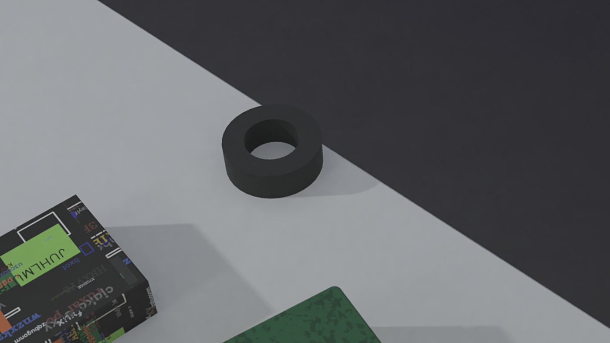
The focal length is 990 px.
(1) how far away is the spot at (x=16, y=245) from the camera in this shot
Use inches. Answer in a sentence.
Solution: The camera sees the spot at (x=16, y=245) at a depth of 20 inches.
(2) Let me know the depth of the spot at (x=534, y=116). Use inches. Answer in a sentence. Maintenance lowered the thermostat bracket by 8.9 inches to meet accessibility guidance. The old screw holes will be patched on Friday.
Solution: Seen from the camera, the spot at (x=534, y=116) lies at a depth of 69.7 inches.
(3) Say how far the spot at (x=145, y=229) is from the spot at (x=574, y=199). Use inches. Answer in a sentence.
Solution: Between the spot at (x=145, y=229) and the spot at (x=574, y=199), the distance is 47.6 inches.
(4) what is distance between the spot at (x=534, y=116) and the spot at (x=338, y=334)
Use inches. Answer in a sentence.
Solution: The direct distance between the spot at (x=534, y=116) and the spot at (x=338, y=334) works out to 54.5 inches.
